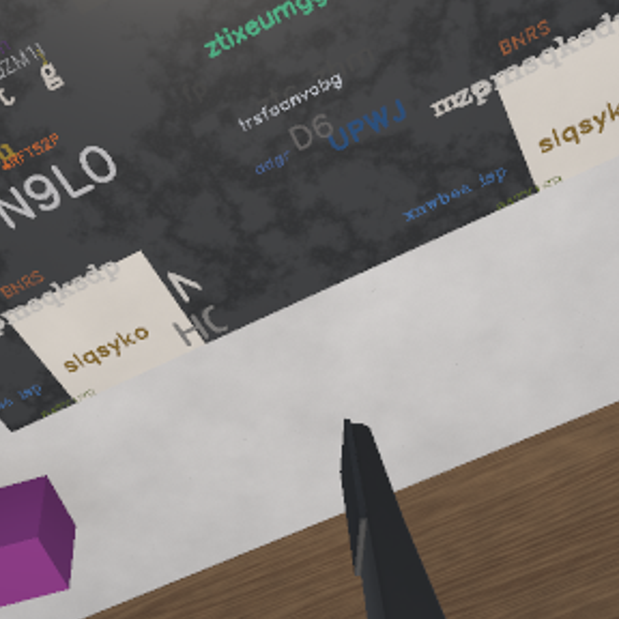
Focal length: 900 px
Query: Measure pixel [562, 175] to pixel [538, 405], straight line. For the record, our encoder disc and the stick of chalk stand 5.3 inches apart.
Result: It's about 6.2 inches.
